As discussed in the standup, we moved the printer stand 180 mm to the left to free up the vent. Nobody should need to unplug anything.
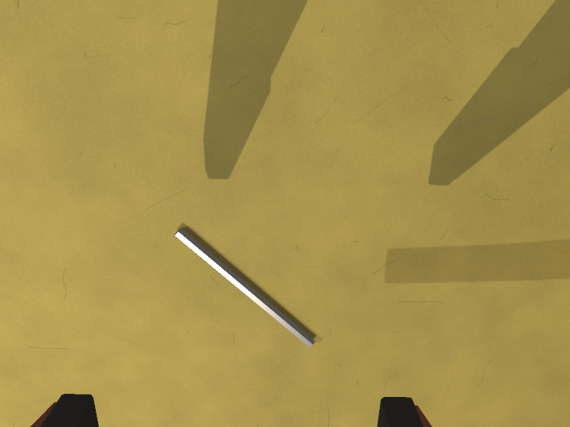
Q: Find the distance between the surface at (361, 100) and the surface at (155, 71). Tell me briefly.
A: 78 mm
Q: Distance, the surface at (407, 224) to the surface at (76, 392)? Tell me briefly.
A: Looks like 185 mm.
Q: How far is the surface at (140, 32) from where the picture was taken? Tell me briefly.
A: Roughly 138 mm from the viewpoint.
